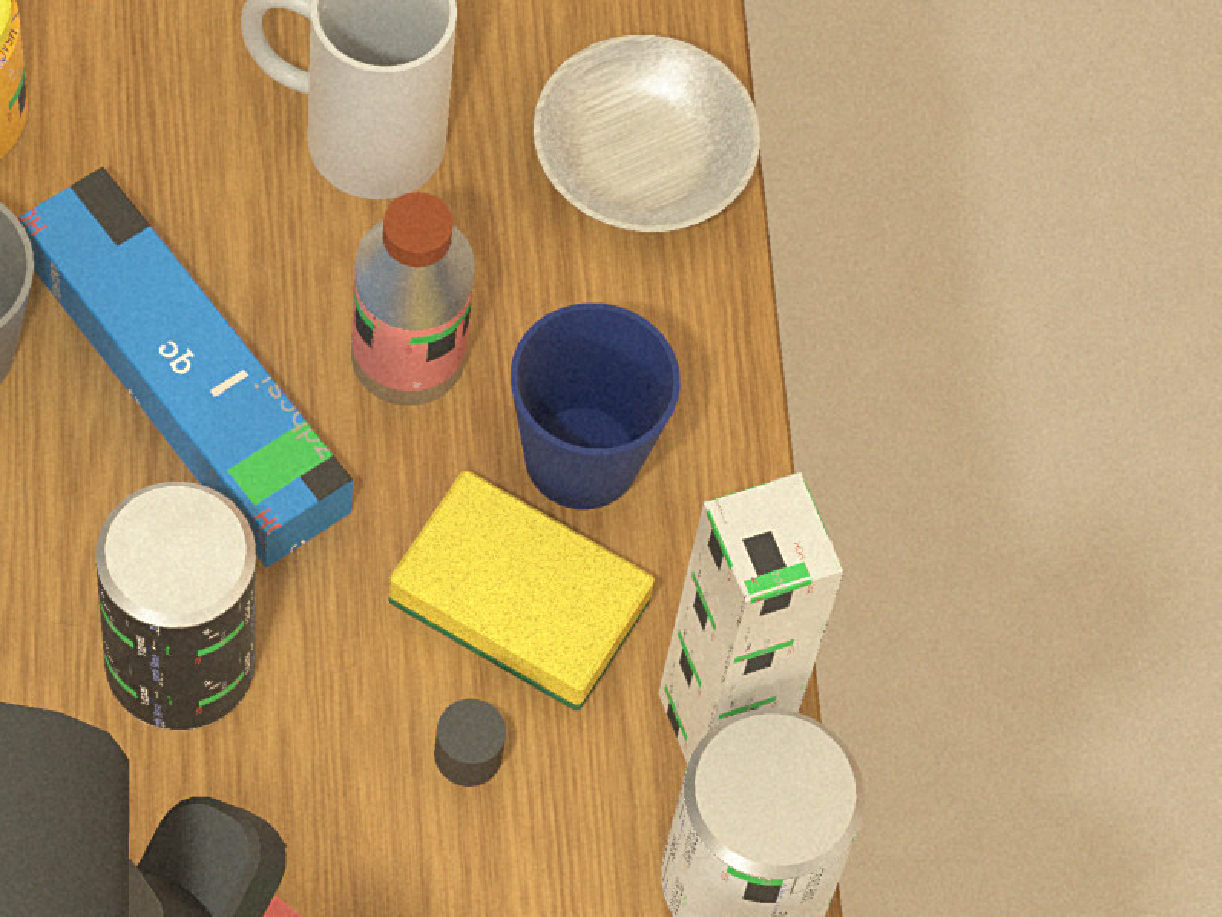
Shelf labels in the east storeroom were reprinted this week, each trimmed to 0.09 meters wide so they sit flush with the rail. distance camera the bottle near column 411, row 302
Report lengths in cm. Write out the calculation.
Real size ≈ 5.0 cm
Endpoints: (355, 293), (470, 304)
Size in pixels = √((470 − 355)² + (304 − 293)²) = 116 px
Focal length ≈ 4010 px
Depth = focal length × real size / size in pixels = 4010 × 5.0 / 116 = 172.8 cm
